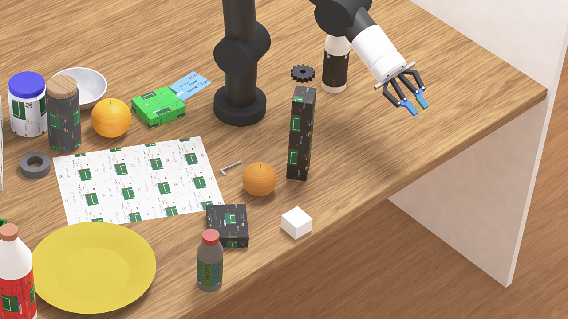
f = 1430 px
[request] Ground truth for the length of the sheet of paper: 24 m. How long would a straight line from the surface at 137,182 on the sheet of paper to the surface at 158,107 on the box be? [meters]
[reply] approx. 0.2 m
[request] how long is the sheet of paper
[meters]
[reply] That 24 m doesn't fit this picture. I'd estimate 0.3 m.
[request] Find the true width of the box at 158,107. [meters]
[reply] approx. 0.09 m
